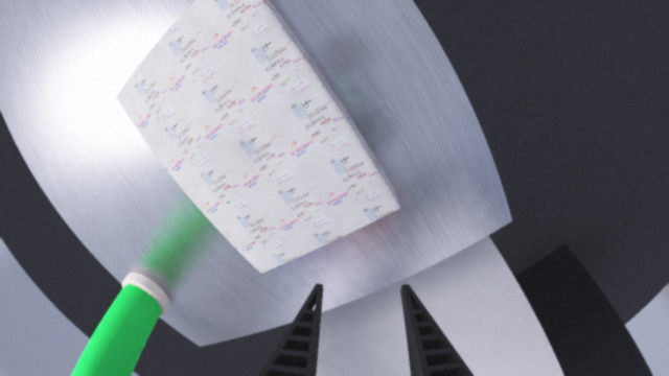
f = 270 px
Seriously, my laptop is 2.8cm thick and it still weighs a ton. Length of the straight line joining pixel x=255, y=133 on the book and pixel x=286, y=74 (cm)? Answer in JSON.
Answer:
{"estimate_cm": 5}
